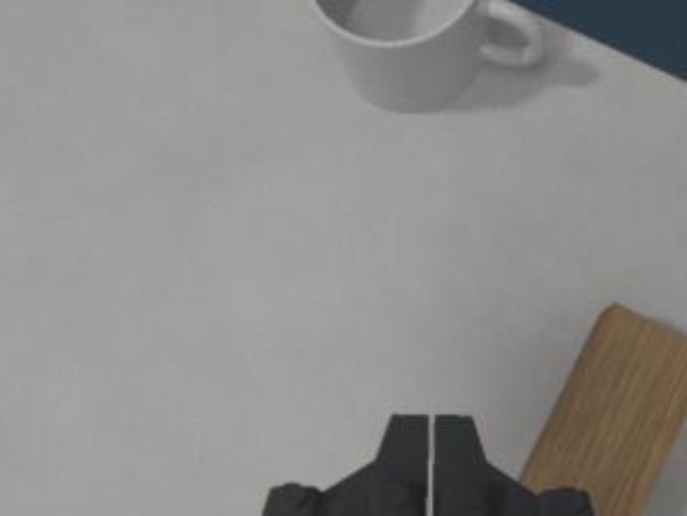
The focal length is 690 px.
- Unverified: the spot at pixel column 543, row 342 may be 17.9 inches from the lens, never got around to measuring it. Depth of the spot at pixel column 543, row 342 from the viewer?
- Roughly 14.3 inches from the viewpoint.
